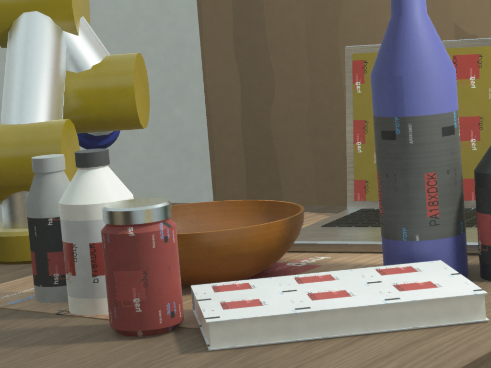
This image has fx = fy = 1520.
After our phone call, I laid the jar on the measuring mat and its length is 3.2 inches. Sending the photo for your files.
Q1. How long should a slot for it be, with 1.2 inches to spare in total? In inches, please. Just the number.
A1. 4.4

